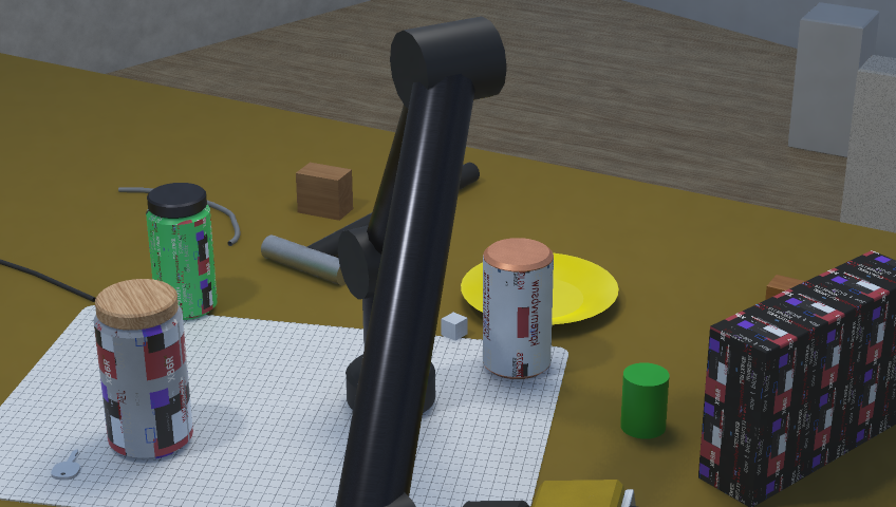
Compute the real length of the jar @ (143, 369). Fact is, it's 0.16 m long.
0.16 m
